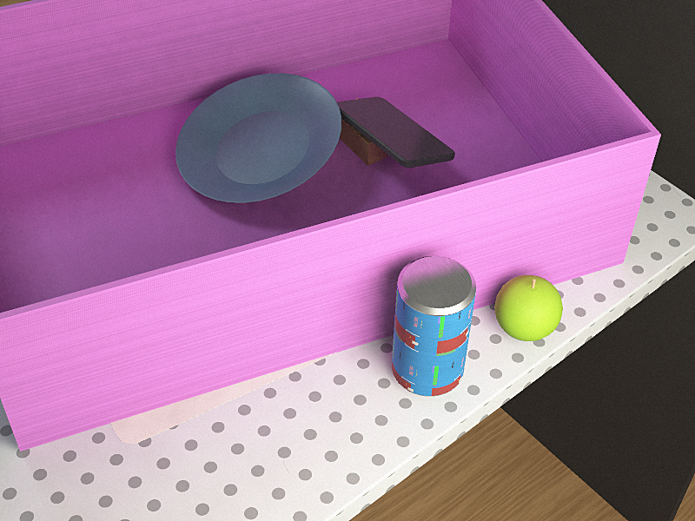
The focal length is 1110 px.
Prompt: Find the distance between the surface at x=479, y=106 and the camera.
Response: 1.269 m

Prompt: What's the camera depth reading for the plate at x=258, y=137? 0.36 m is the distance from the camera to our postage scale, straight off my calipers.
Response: 1.201 m

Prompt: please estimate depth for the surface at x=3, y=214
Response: 1.142 m

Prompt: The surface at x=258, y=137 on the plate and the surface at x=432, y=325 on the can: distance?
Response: 0.375 m

